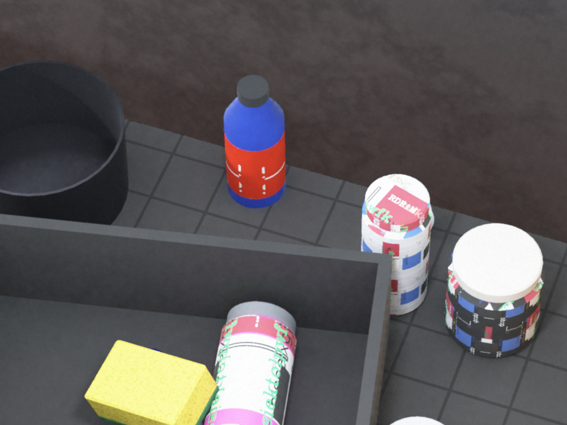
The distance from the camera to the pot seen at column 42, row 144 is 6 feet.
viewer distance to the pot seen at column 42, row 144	6 feet
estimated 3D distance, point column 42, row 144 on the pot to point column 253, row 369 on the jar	1 foot
